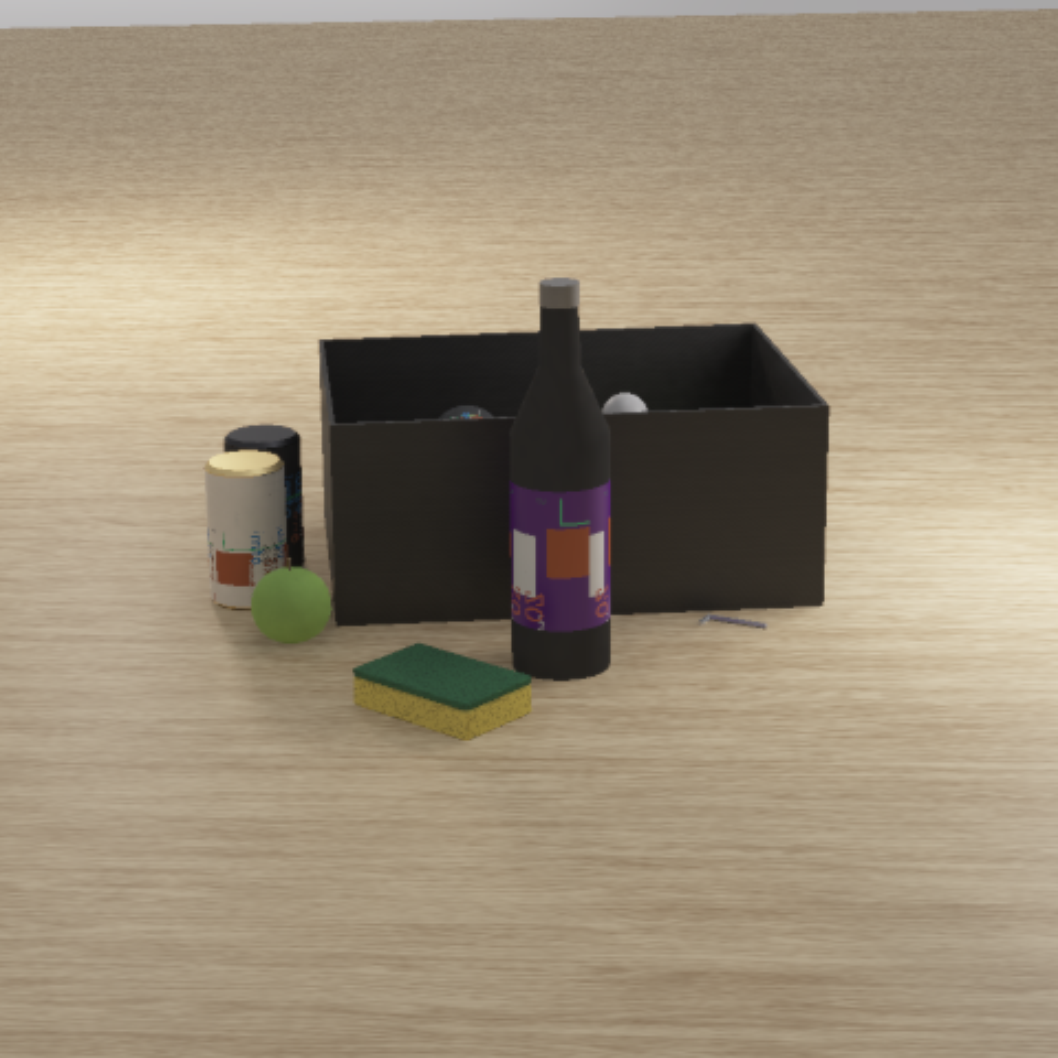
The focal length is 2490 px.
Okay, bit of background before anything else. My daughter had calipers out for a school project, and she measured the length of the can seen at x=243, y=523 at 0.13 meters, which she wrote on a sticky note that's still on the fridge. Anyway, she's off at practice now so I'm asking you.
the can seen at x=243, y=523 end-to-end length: 0.13 meters.
